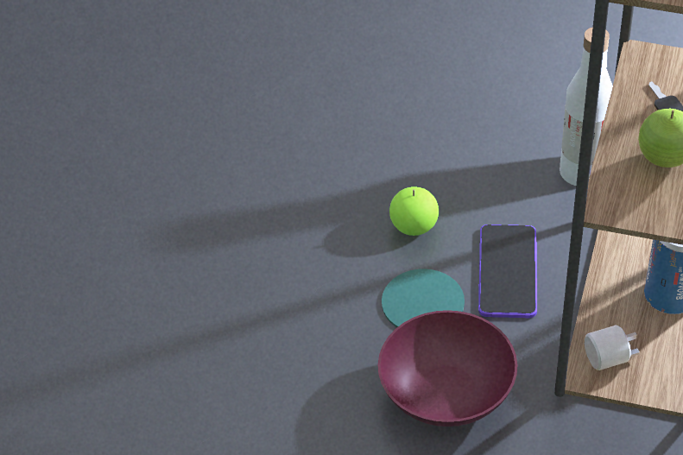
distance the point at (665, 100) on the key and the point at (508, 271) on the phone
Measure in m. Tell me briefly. Around 0.33 metres.
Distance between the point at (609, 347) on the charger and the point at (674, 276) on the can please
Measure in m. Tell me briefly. roughly 0.12 metres
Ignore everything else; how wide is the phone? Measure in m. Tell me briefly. Around 0.07 metres across.
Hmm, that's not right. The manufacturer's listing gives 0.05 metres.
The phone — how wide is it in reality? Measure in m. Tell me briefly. Using the given value, 0.05 metres.
